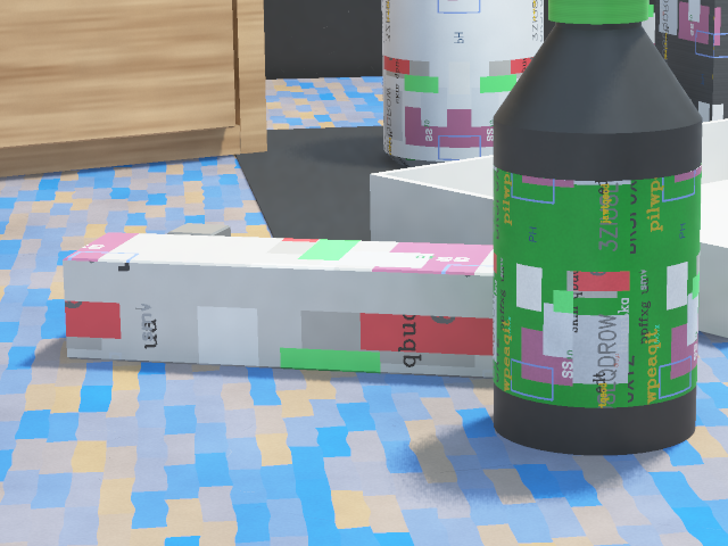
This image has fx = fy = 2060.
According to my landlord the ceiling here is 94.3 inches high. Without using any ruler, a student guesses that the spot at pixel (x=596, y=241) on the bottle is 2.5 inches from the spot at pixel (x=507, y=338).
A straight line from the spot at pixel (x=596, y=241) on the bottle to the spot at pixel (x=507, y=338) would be 1.8 inches long.
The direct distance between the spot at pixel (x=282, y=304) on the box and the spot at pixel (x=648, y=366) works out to 5.9 inches.
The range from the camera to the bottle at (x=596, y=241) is 23.8 inches.
